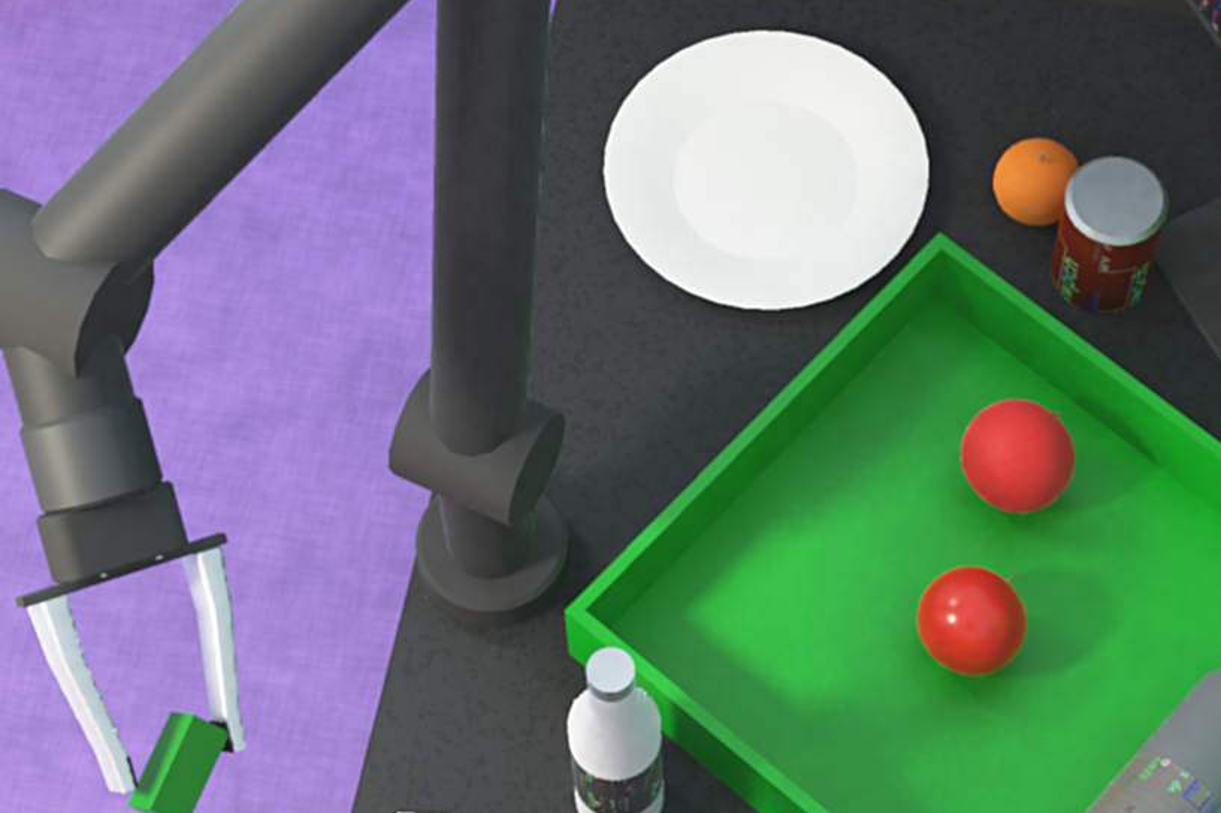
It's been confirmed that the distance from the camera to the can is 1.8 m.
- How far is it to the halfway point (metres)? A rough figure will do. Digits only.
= 0.9
